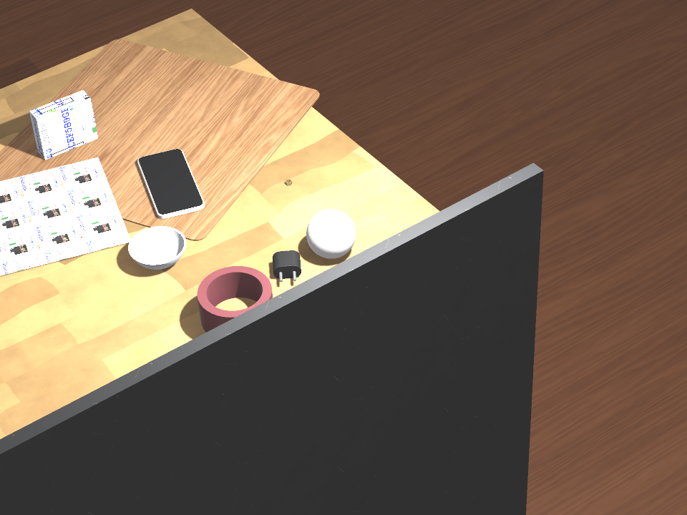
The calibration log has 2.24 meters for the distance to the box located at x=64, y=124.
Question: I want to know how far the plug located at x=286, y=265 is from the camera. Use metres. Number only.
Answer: 2.05

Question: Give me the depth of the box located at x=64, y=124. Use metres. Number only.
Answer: 2.24

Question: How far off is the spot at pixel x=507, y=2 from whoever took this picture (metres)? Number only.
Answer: 3.95

